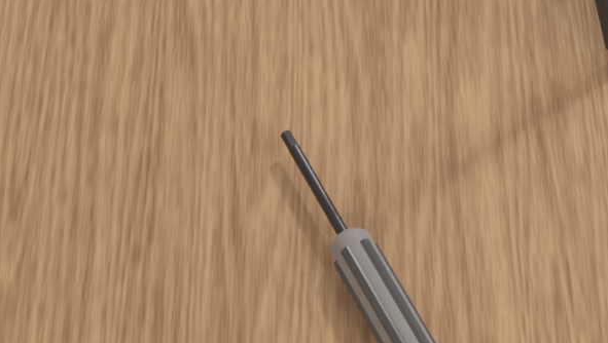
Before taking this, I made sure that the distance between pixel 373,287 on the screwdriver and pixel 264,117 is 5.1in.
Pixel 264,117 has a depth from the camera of 33.2in.
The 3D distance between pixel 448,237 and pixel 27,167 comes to 8.2in.
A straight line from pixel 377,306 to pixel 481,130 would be 5.4in long.
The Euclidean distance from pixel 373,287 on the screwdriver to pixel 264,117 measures 5.1in.
